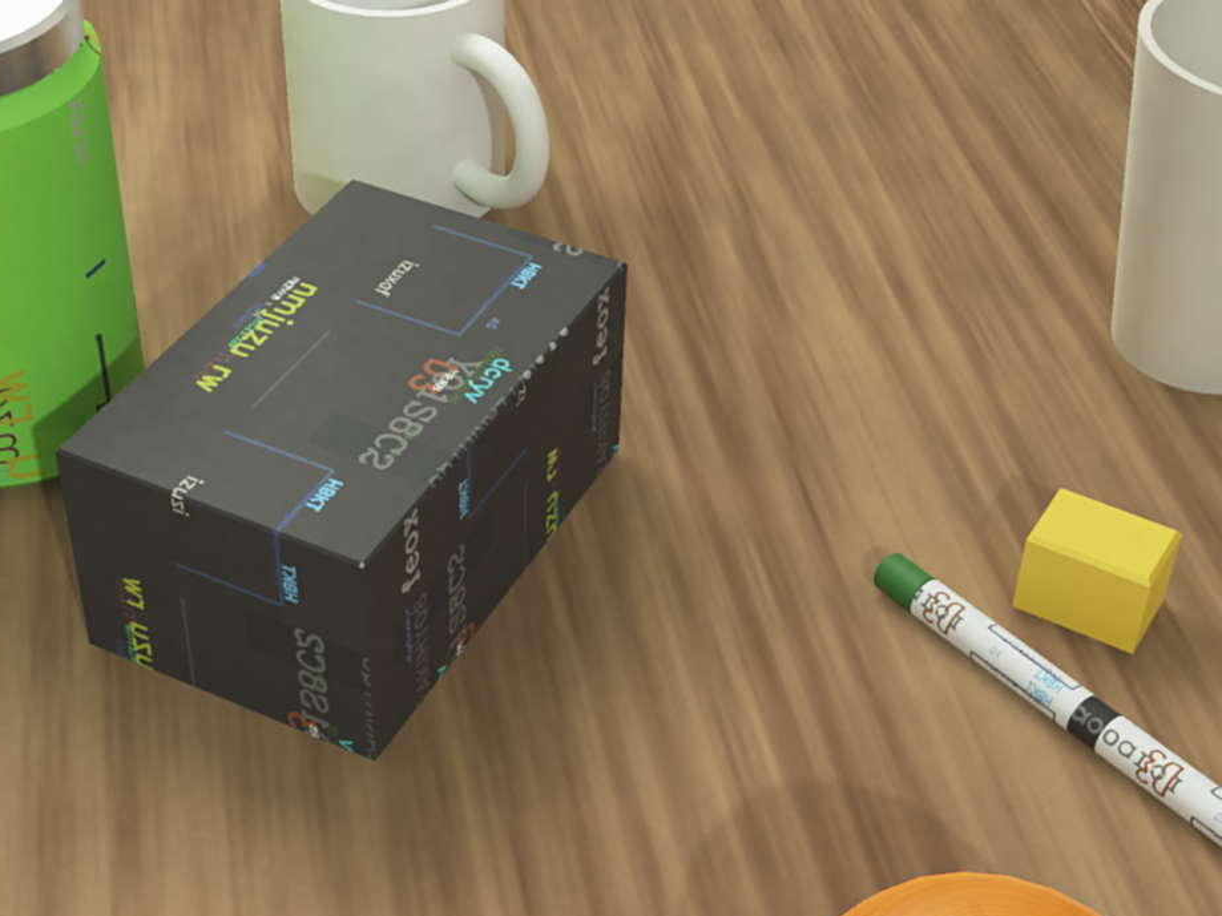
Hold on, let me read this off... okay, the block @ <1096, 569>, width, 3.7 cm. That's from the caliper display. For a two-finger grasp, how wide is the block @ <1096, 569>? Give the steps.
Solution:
Physical size ≈ 3.7 cm (as stated)
So the width is 3.7 cm.
